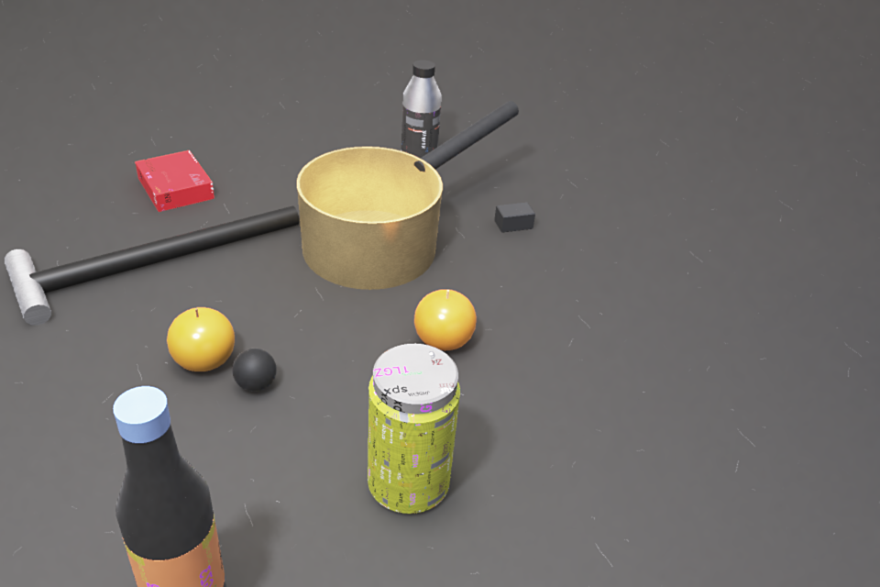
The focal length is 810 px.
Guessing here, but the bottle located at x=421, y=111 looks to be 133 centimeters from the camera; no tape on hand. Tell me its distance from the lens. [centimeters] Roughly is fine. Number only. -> 112
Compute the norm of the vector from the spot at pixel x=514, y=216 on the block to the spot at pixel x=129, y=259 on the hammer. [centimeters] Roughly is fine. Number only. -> 47
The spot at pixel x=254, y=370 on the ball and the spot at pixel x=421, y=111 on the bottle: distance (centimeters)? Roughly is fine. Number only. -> 49
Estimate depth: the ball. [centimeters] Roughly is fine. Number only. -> 78
